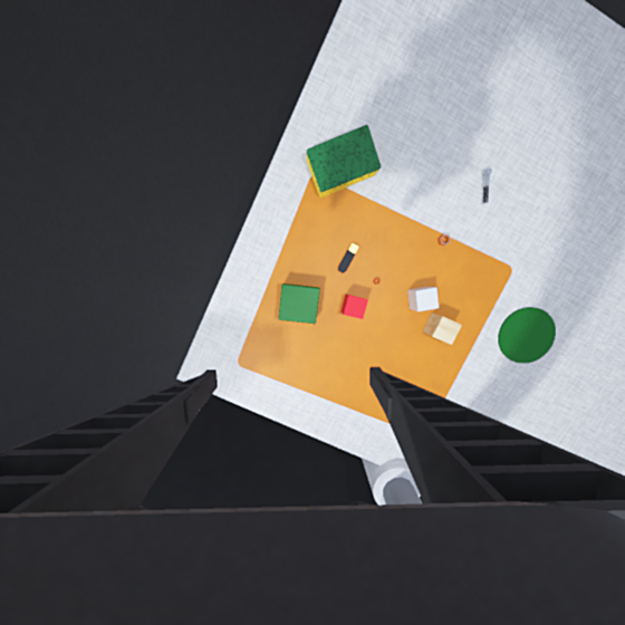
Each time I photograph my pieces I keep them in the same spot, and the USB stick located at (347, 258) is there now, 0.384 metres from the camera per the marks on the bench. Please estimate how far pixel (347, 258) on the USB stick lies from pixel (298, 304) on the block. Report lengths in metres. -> 0.108 metres.
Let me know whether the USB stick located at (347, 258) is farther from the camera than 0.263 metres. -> Yes.
